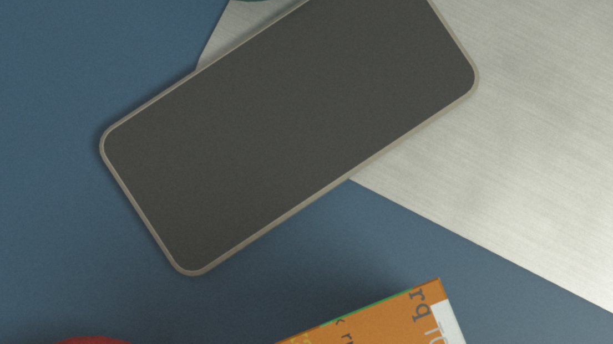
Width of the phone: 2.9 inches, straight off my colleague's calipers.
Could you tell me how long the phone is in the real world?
6 inches
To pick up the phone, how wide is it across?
2.9 inches
